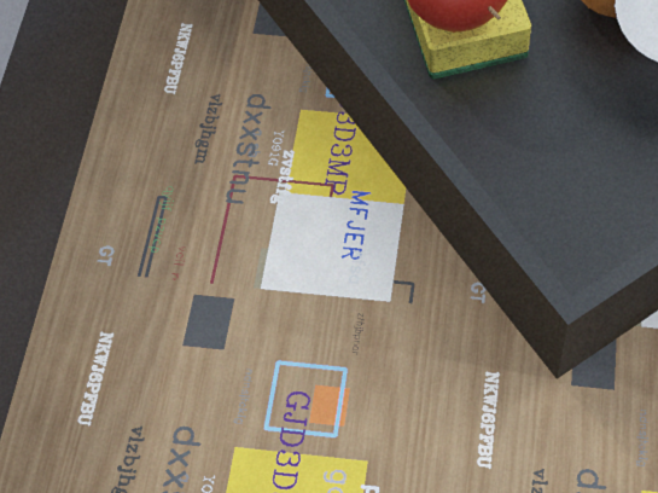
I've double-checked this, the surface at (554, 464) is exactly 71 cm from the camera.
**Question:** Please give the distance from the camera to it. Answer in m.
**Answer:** 0.71

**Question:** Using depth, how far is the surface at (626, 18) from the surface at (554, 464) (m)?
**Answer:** 0.272

